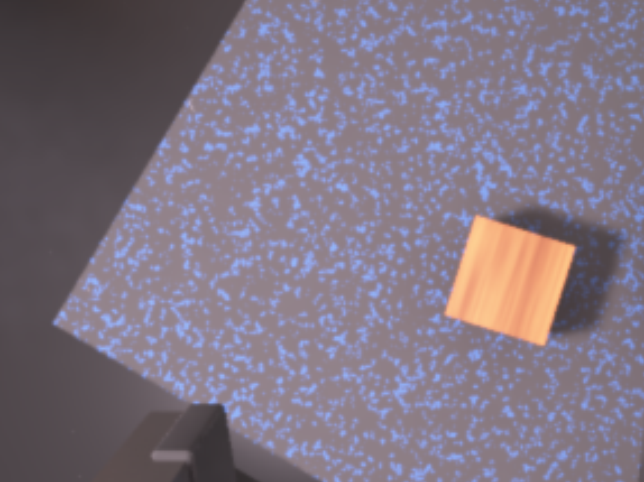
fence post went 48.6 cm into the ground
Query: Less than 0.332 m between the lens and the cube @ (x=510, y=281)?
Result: No.
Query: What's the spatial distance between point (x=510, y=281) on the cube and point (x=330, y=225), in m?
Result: 0.13 m.
